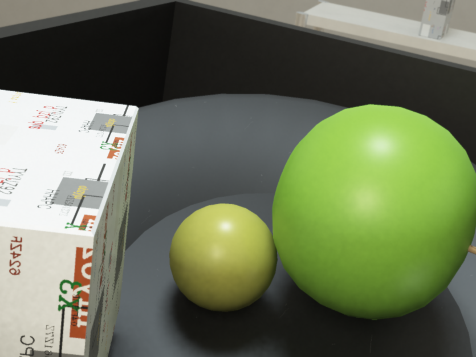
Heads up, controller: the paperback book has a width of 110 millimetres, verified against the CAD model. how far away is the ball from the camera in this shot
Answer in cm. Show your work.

Physical span ≈ 3.8 cm
Edge pixels: (172, 272), (273, 243)
Span in the image = √((273 - 172)² + (272 - 243)²) = 105 px
Focal length ≈ 980 px
Depth = focal length · physical span / span in the image = 980 · 3.8 / 105 = 35.5 cm
